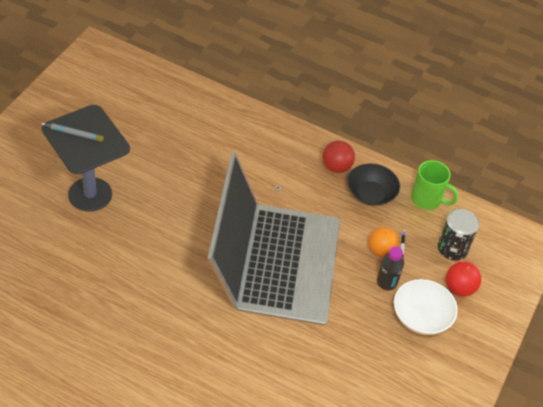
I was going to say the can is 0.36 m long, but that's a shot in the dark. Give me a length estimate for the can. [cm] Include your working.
Distance from the camera ≈ 234.3 cm
Edge pixels: (448, 259), (467, 210)
Apparent size = √((467 - 448)² + (259 - 210)²) = 53 px
Focal length ≈ 1020 px
Real size = distance from the camera × apparent size / focal length = 234.3 × 53 / 1020 = 12.2 cm
